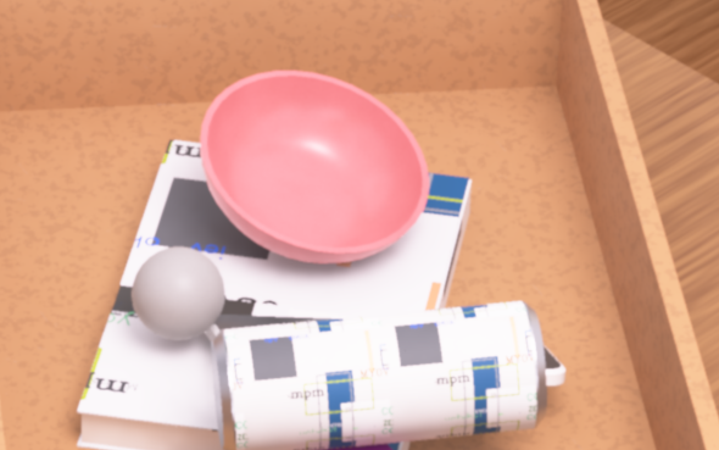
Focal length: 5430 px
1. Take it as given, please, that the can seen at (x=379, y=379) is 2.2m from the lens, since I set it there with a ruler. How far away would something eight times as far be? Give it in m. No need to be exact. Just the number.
17.6
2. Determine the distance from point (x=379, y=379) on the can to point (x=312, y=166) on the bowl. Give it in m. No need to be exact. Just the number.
0.2
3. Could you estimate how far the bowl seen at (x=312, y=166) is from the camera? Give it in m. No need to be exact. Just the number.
2.4
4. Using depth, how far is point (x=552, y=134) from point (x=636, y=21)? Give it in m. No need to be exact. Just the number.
1.3
